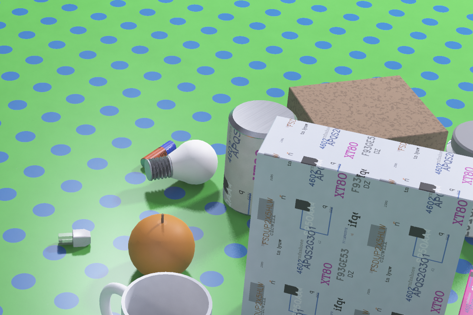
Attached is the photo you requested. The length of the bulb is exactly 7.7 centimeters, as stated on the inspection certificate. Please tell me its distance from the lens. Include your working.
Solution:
Real size = 7.7 cm (as stated)
Endpoints: (144, 162), (217, 162)
Size in pixels = 217 - 144 = 73 px
Focal length: about 1000 px
Depth = focal length * real size / size in pixels = 1000 * 7.7 / 73 = 105.5 cm
